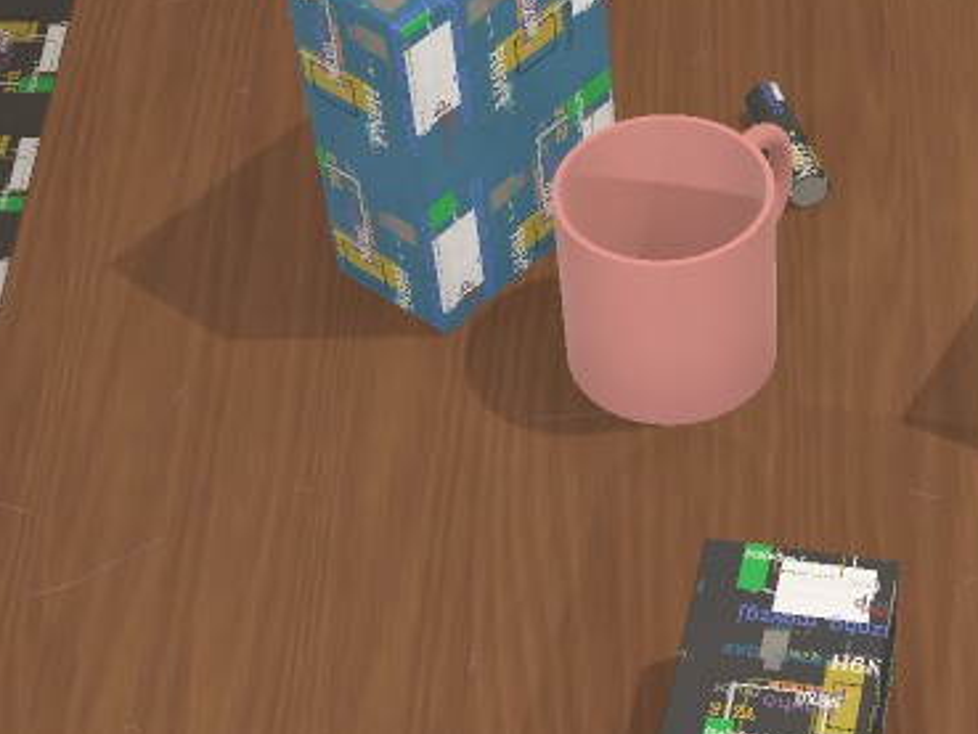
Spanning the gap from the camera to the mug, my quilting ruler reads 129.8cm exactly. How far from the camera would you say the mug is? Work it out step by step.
Depth = 129.8 cm (as stated)
There's nothing to calculate: the depth is 129.8 cm.
